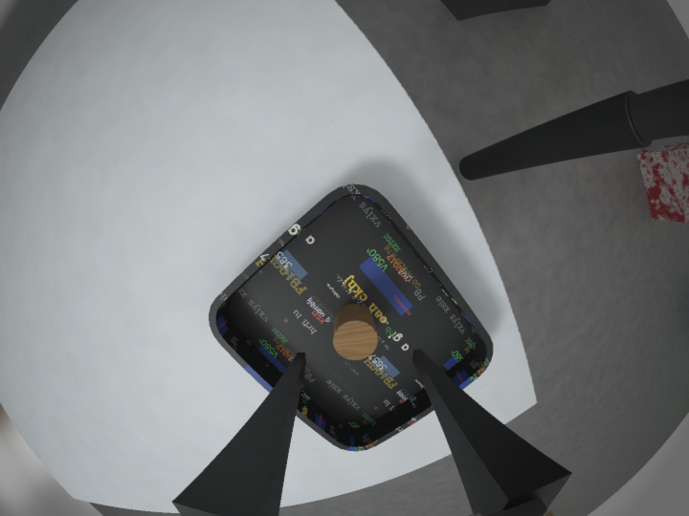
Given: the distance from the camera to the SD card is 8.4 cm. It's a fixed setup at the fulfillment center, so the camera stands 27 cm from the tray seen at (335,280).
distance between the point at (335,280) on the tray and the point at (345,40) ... 25 cm
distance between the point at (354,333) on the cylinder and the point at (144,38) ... 45 cm
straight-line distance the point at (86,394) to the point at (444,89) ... 132 cm
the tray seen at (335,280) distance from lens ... 27 cm
